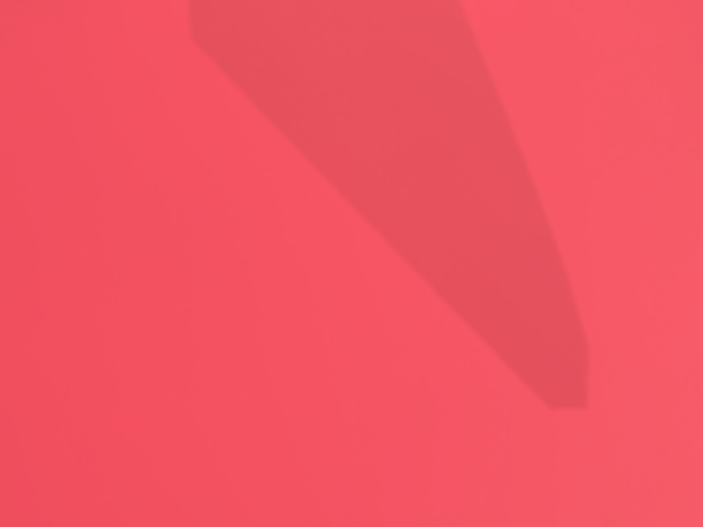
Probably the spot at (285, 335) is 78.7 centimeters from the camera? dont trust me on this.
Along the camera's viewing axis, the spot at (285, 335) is 17.7 centimeters out.
